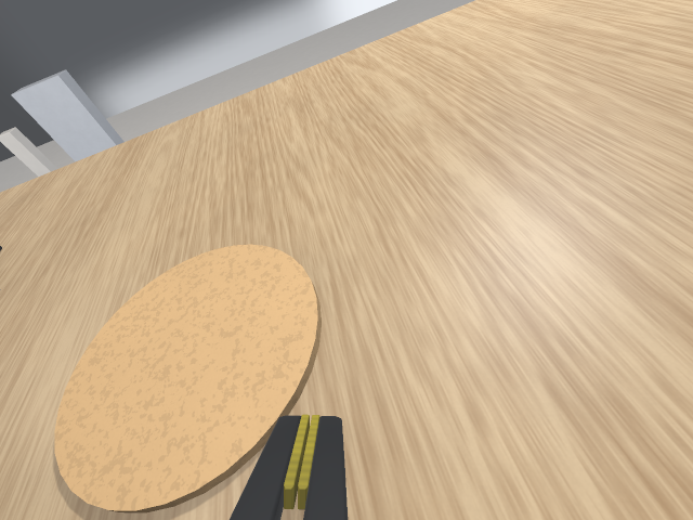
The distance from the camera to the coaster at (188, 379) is 12 centimetres.
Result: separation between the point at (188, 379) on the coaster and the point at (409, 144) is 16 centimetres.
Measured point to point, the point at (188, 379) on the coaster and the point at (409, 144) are 16 centimetres apart.
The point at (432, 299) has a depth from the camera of 12 centimetres.
